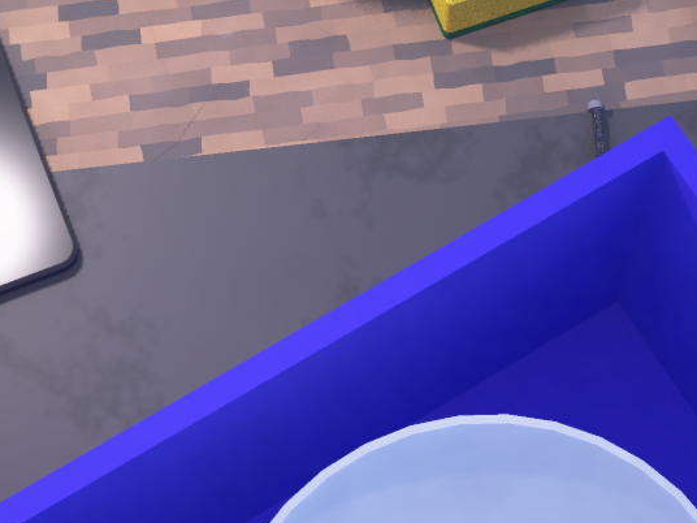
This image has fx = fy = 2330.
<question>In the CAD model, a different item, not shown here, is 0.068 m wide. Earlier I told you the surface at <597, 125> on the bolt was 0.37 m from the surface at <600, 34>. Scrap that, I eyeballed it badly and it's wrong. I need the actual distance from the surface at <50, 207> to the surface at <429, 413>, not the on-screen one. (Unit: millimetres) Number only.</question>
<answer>191</answer>
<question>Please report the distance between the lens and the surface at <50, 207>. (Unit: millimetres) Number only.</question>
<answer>1029</answer>
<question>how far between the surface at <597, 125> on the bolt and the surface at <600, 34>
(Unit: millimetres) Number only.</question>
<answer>50</answer>
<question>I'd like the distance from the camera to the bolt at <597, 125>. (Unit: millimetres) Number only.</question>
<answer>1045</answer>
